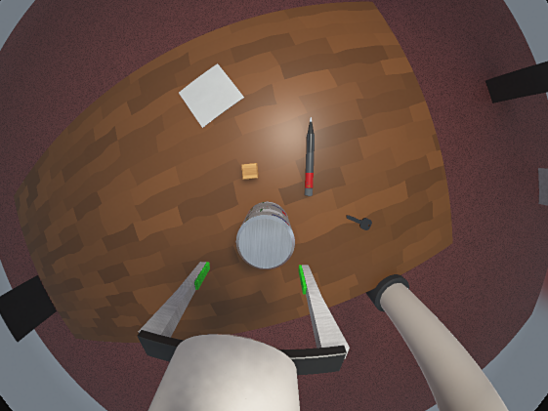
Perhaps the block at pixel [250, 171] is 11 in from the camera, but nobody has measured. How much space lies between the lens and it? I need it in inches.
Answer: 12.8 in.
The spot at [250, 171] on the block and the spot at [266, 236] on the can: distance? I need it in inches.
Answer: 4.7 in.
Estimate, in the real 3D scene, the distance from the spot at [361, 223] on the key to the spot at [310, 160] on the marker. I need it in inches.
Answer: 5.9 in.
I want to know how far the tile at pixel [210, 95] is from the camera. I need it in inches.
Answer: 12.6 in.
